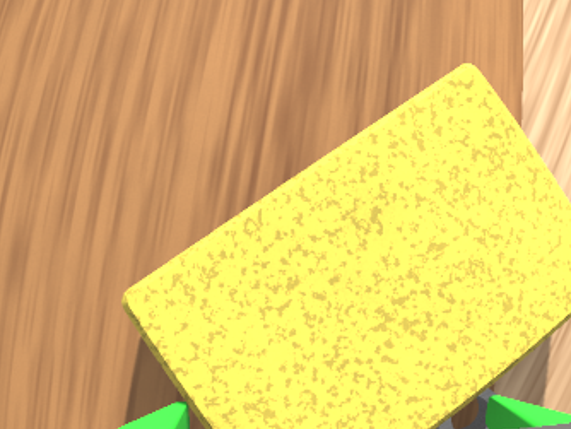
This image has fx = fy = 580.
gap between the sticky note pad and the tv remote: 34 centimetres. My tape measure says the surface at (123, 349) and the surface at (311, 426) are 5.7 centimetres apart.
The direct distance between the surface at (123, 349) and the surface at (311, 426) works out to 5.7 centimetres.
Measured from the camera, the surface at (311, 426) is 11.6 centimetres away.
